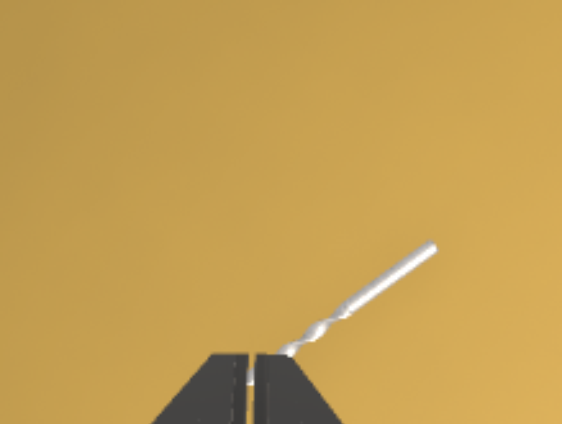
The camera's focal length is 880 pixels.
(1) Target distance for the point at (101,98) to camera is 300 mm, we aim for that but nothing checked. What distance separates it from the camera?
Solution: 268 mm
